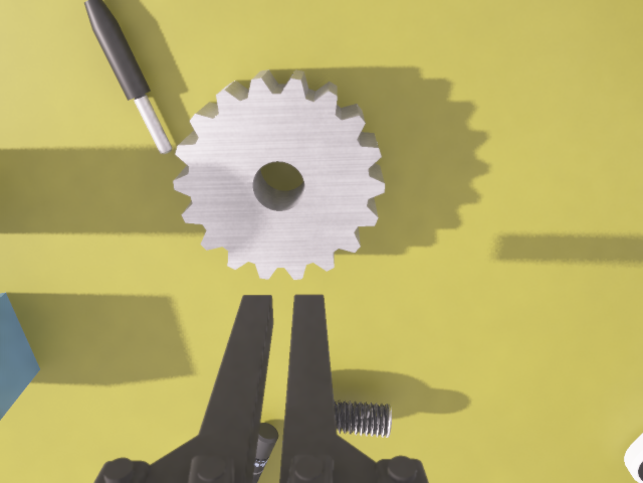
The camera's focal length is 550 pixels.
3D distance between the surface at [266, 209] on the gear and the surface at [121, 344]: 8.5 cm.
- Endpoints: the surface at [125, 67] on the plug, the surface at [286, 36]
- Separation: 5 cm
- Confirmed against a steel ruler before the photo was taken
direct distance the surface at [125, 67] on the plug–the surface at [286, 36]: 5 cm.
